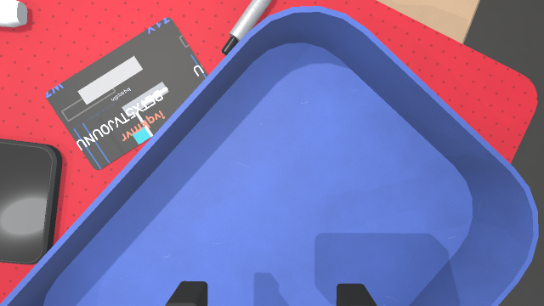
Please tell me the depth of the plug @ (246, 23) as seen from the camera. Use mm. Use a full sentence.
Measured from the camera, the plug @ (246, 23) is 173 millimetres away.
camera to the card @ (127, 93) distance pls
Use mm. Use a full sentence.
The card @ (127, 93) sits 179 millimetres from the camera.
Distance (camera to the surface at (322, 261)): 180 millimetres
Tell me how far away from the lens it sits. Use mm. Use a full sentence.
The distance between the lens and the surface at (322, 261) is 180 millimetres.
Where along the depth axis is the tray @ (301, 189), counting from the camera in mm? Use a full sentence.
The z-distance from the camera to the tray @ (301, 189) is 179 millimetres.
